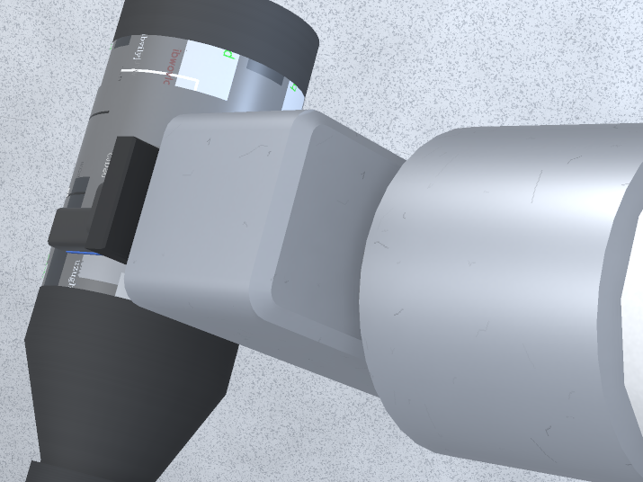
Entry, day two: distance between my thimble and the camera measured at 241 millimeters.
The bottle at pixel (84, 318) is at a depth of 326 millimeters.
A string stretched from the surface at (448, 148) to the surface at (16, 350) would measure 780 millimeters.
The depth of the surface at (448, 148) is 266 millimeters.
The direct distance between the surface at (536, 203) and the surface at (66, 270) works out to 131 millimeters.
